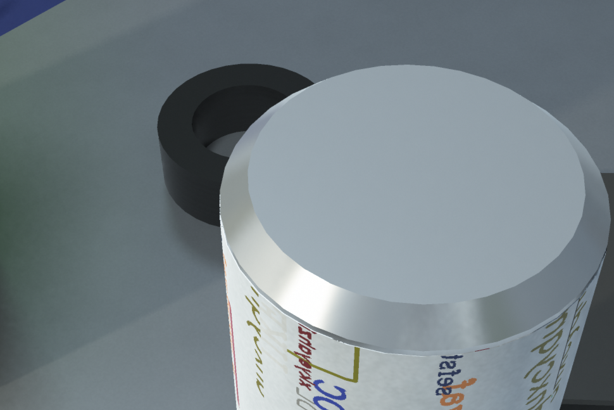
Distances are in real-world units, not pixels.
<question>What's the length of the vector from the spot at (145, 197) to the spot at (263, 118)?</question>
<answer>17.7 cm</answer>
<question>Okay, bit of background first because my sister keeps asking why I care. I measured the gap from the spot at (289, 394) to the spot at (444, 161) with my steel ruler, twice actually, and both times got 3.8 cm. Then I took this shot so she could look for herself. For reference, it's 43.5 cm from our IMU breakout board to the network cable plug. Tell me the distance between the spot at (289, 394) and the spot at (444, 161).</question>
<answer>3.8 cm</answer>
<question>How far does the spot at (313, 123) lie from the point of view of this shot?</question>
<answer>15.6 cm</answer>
